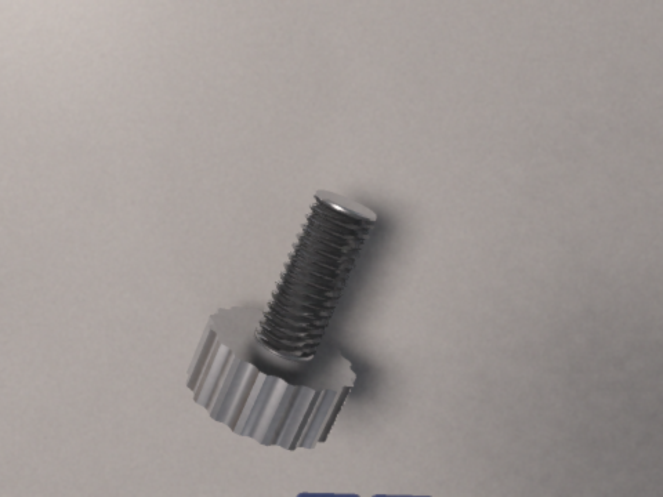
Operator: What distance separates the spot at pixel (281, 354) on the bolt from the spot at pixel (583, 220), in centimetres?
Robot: 11 cm.
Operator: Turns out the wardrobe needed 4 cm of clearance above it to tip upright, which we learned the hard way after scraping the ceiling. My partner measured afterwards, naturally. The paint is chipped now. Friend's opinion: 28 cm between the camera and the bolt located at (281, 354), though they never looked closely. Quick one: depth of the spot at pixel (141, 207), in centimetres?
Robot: 22 cm.
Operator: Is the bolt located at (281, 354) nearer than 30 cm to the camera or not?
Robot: Yes.
